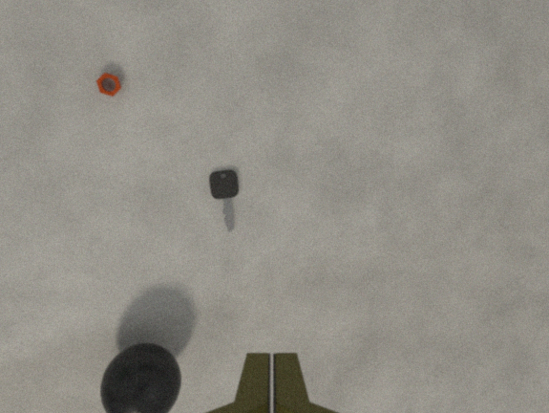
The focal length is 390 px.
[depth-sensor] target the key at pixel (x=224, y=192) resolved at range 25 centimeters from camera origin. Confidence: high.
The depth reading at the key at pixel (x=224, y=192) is 25 centimeters.
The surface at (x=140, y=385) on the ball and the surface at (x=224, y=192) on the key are 12.3 centimeters apart.
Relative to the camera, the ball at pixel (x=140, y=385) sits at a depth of 23.1 centimeters.
